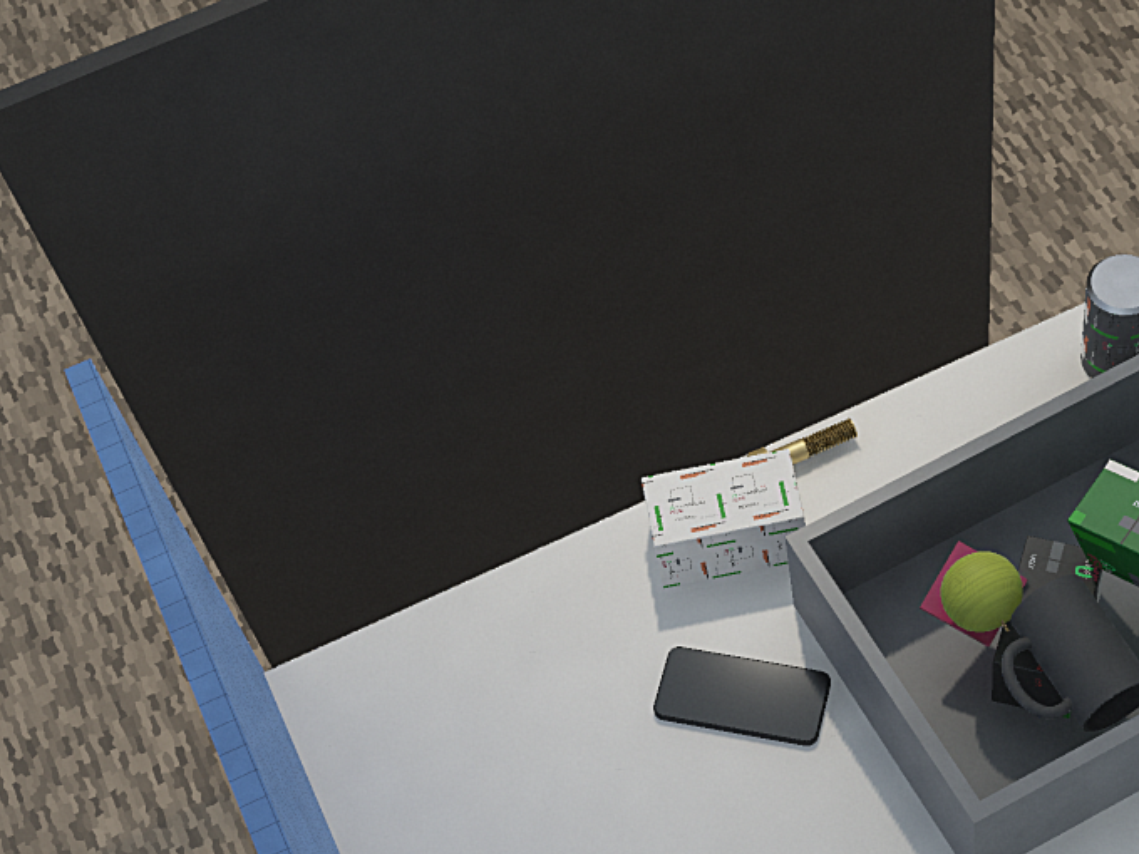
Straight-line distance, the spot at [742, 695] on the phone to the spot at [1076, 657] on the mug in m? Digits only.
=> 0.31
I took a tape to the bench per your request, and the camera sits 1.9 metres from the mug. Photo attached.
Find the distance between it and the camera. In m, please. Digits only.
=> 1.9
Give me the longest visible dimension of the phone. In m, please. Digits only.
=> 0.15
